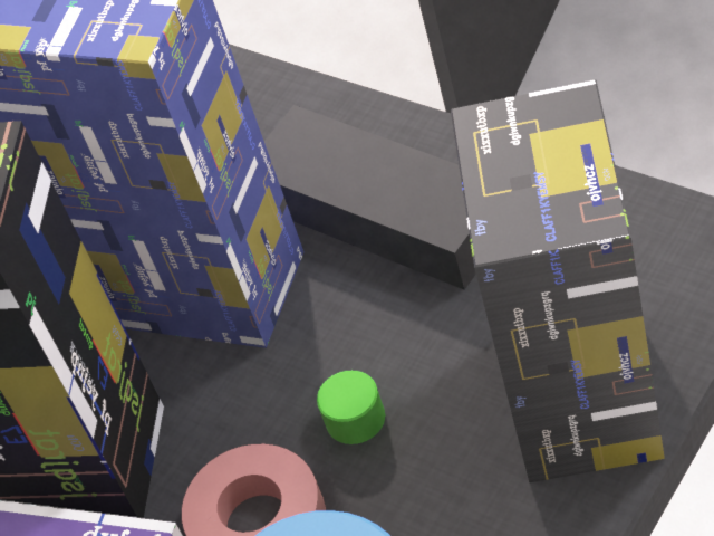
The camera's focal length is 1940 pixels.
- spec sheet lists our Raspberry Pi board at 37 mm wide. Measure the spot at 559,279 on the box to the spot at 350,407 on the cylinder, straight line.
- 176 mm
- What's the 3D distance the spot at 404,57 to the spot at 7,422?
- 1228 mm
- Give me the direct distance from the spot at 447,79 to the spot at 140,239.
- 897 mm
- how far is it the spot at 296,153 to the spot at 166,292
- 112 mm
